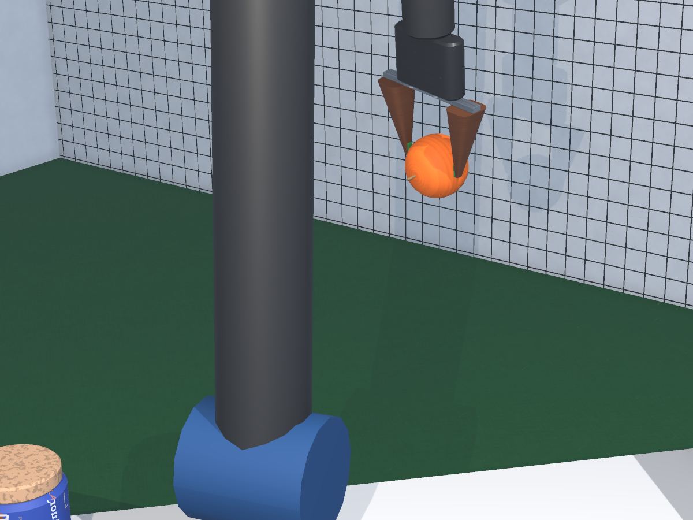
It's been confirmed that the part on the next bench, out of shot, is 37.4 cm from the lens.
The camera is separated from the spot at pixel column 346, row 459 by 117.4 cm.
